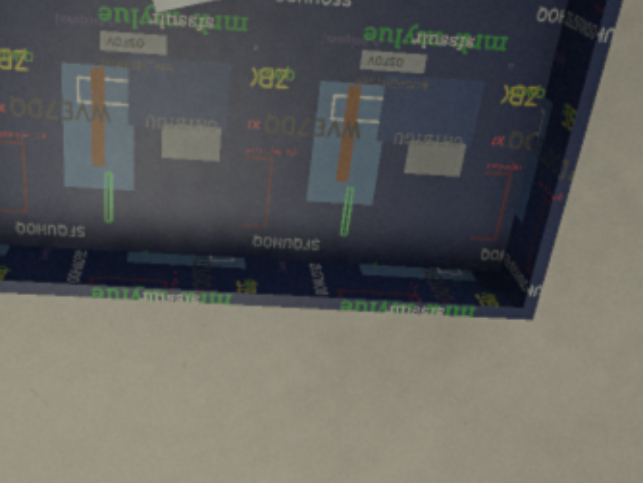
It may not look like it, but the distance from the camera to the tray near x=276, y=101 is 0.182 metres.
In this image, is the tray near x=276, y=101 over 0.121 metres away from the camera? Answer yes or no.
yes

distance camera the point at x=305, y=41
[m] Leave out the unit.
0.178

